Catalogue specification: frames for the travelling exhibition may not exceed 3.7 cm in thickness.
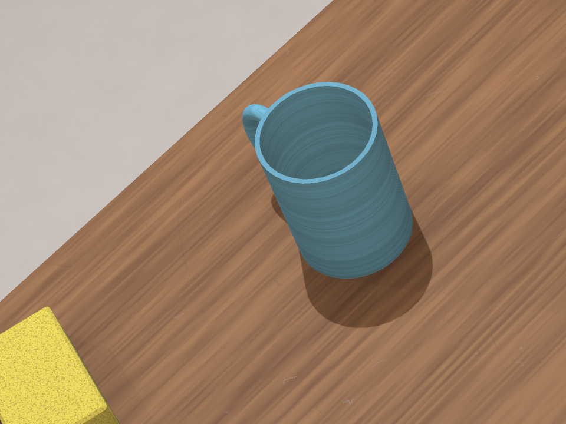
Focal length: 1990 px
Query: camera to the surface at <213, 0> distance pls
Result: 250 cm
